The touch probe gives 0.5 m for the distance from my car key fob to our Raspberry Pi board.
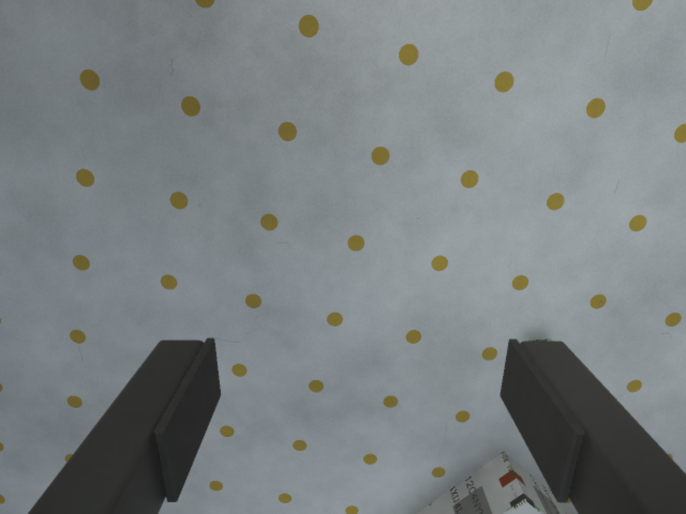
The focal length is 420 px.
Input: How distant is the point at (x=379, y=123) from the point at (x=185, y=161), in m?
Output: The direct distance between the point at (x=185, y=161) and the point at (x=379, y=123) works out to 0.09 m.
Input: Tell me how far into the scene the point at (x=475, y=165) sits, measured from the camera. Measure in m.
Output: Relative to the camera, the point at (x=475, y=165) sits at a depth of 0.19 m.
